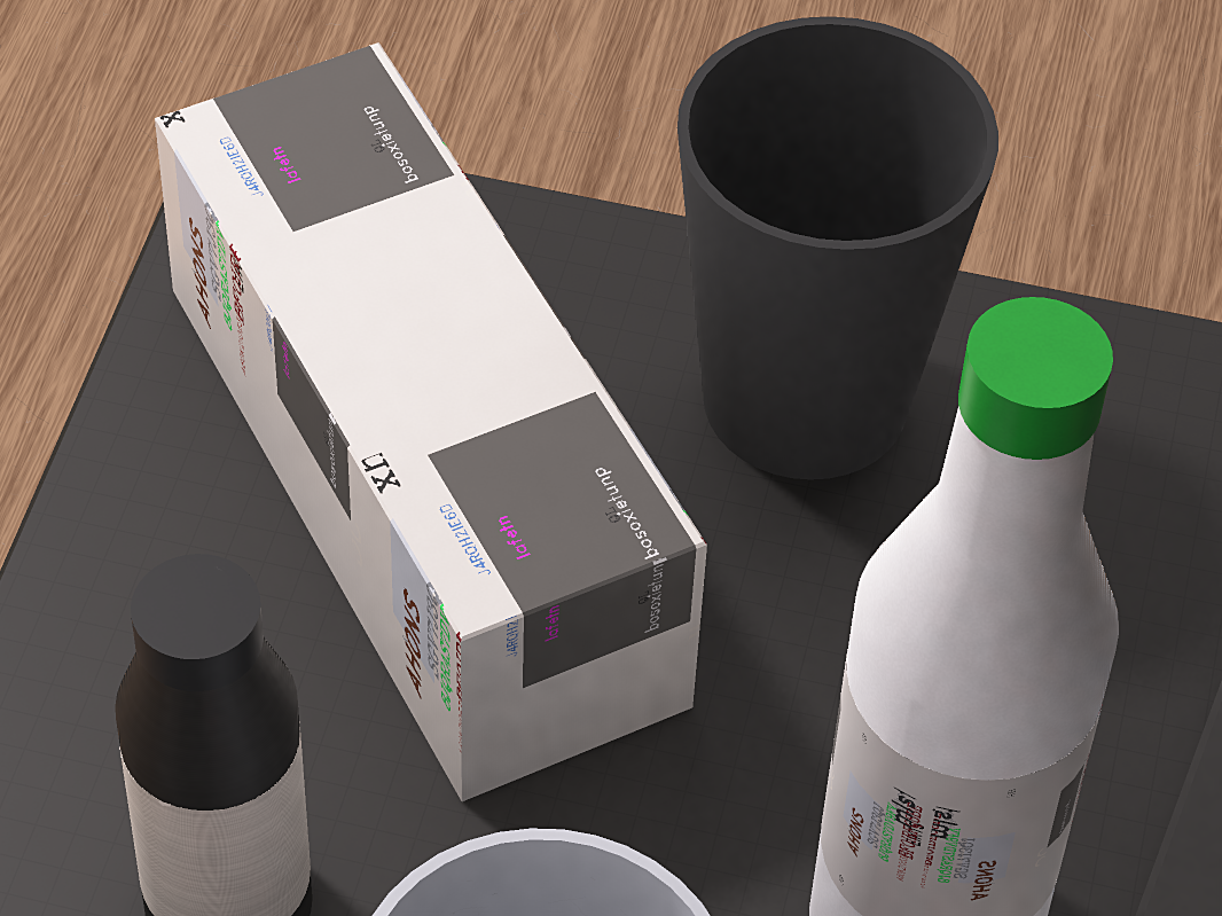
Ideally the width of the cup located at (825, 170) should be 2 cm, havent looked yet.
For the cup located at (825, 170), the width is 8 cm.
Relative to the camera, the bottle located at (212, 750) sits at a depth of 80 cm.
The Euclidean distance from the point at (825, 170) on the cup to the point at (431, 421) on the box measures 15 cm.
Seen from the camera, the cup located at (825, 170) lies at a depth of 96 cm.
